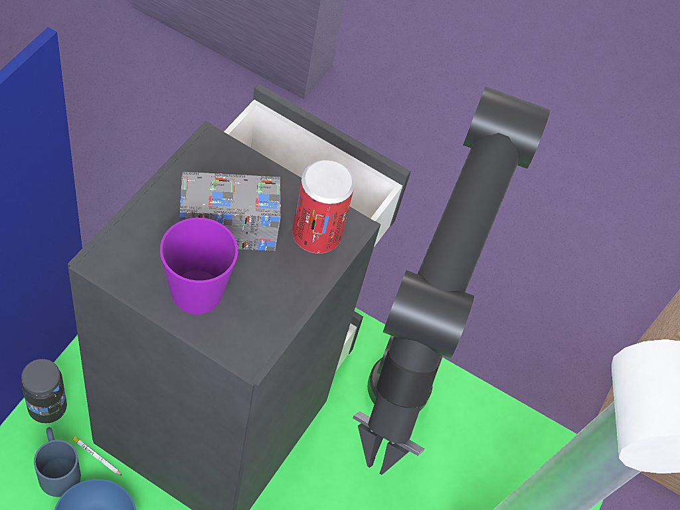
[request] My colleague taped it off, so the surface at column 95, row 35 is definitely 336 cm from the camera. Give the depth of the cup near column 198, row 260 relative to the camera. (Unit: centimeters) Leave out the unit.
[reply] 133.5
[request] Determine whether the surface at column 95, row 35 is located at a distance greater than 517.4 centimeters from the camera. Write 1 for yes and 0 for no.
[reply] 0
